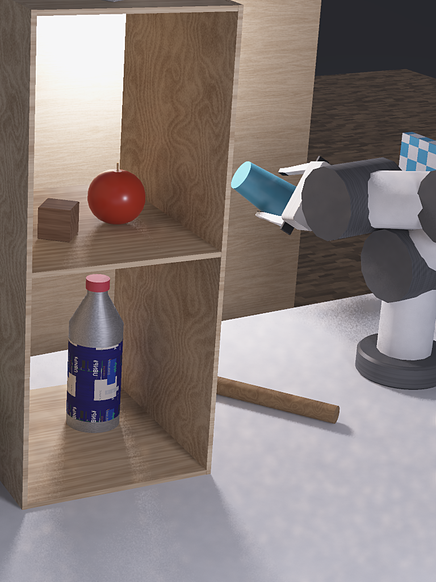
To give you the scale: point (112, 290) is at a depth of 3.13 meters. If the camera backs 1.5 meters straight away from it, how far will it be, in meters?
4.63 meters
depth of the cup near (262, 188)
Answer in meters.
Approximately 2.86 meters
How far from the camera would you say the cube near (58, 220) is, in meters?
Approximately 2.1 meters
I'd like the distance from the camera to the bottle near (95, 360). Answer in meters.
Approximately 2.29 meters
